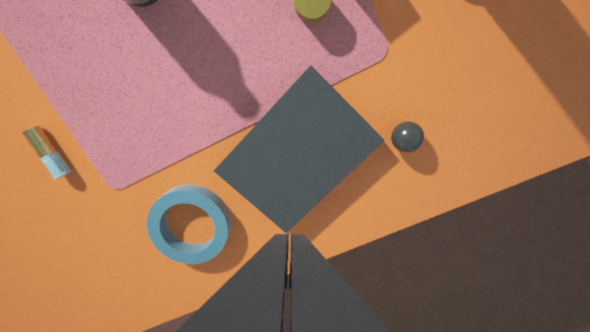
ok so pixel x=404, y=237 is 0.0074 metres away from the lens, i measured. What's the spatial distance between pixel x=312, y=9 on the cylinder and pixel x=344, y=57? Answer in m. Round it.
0.07 metres.

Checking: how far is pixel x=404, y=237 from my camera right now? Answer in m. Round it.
Roughly 1.4 metres. The 0.0074 metres figure must have the wrong number or unit.

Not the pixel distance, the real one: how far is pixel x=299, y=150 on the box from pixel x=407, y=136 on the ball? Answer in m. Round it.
0.13 metres.

